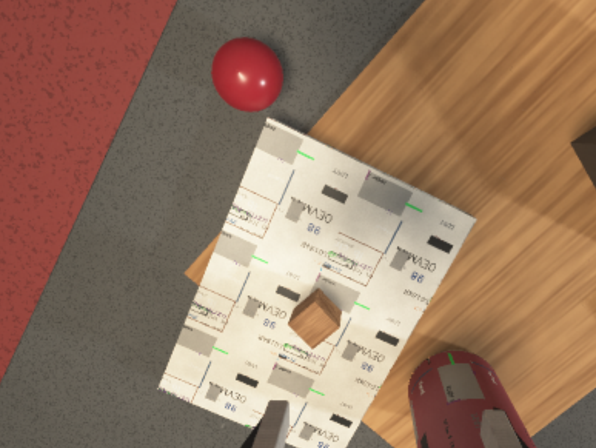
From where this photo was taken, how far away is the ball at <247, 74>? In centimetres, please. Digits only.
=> 22
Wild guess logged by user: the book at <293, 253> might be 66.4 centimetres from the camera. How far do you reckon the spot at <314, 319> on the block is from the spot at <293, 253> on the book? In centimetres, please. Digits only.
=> 4.5
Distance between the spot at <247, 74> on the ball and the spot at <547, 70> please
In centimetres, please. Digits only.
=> 17.5
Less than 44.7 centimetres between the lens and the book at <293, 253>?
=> Yes.
